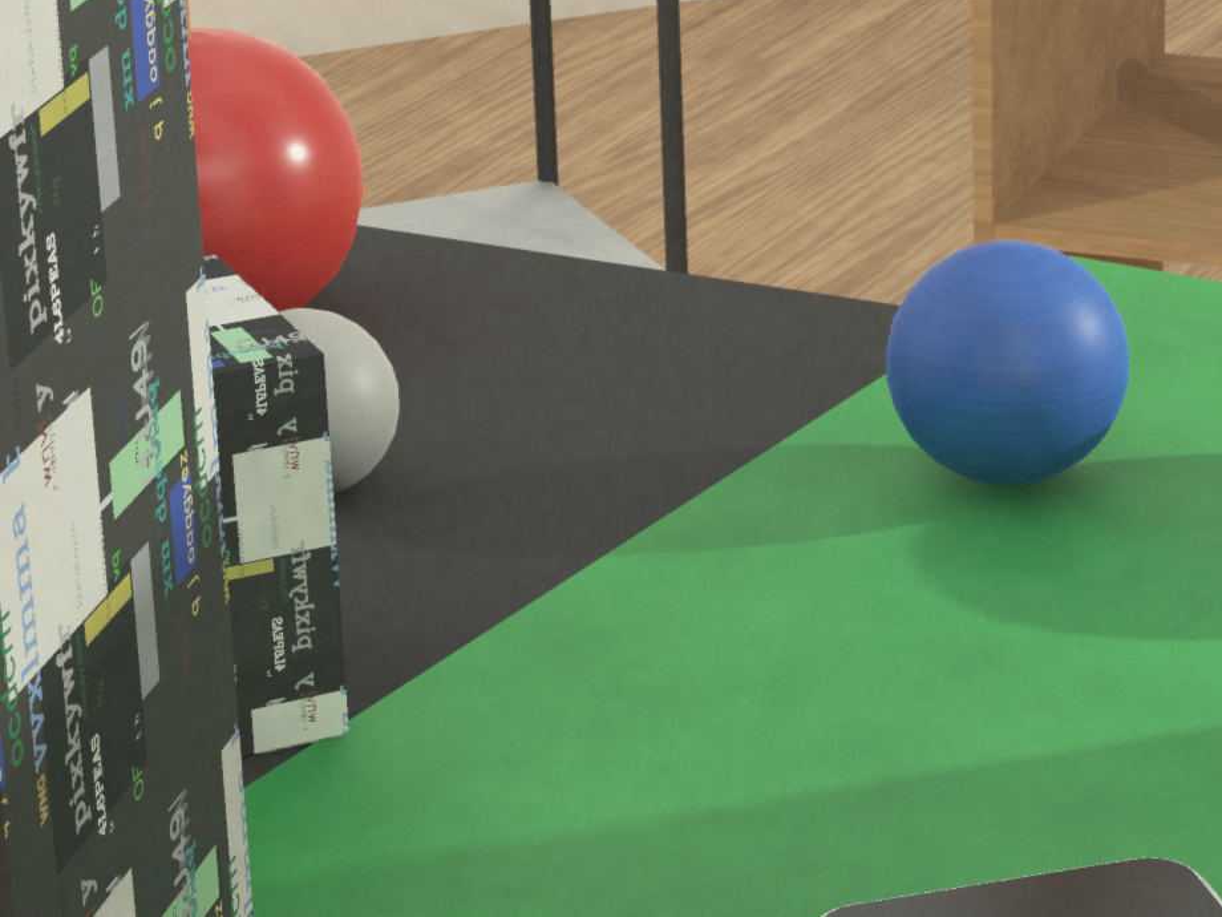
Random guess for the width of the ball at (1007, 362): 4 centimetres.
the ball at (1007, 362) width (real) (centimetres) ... 5
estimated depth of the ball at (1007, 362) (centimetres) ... 87
